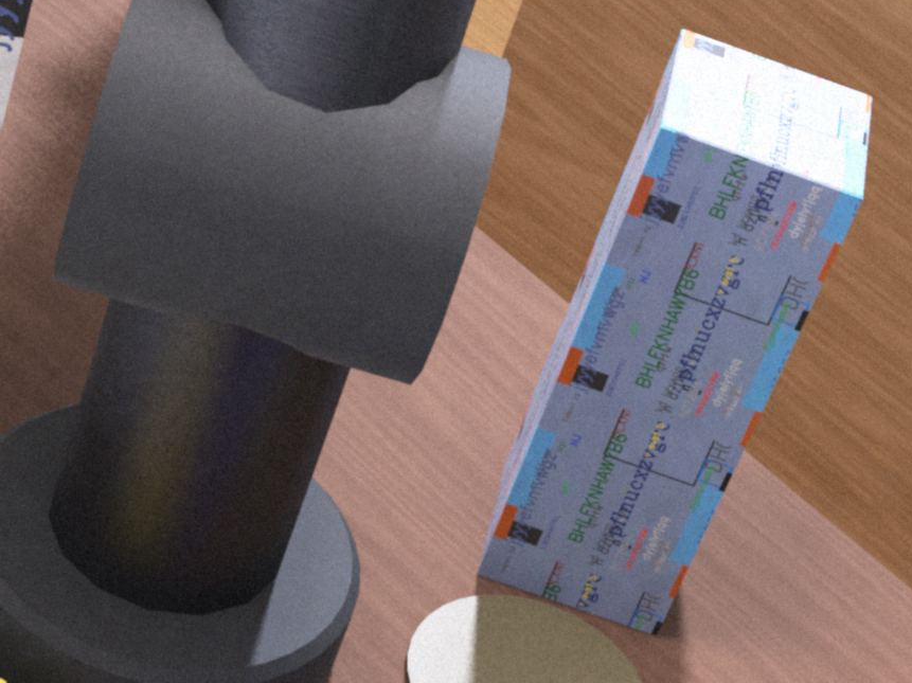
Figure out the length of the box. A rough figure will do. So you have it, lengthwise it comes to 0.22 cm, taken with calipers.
That 0.22 cm doesn't fit this picture. I'd estimate 0.22 metres.
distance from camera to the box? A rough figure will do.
0.95 metres from the camera.
